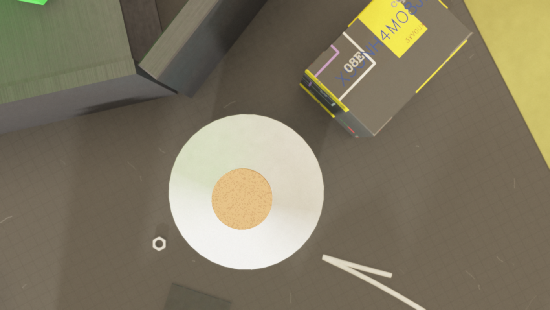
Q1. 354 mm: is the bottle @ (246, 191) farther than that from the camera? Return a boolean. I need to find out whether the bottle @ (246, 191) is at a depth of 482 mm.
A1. True.

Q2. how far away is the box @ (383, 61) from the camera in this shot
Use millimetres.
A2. 645 mm, roughly.

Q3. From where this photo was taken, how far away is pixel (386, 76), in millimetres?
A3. Pixel (386, 76) sits about 645 mm away.

